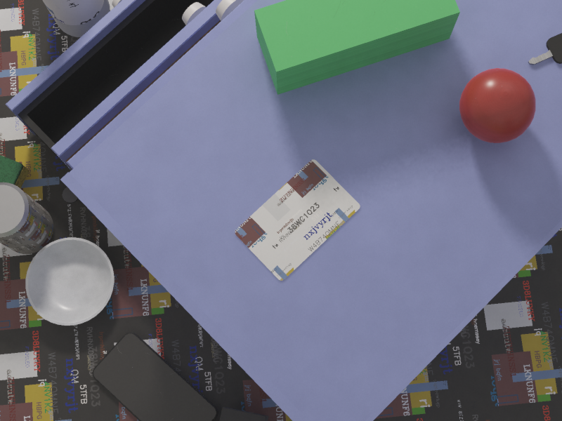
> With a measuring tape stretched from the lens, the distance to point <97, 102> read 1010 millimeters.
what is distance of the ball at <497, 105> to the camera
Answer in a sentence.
The ball at <497, 105> is at a depth of 564 millimeters.
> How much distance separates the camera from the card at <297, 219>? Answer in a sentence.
The distance between the lens and the card at <297, 219> is 596 millimeters.
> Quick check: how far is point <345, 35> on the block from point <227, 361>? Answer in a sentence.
The straight-line distance between point <345, 35> on the block and point <227, 361> is 471 millimeters.
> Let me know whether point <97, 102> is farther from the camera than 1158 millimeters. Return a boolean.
False
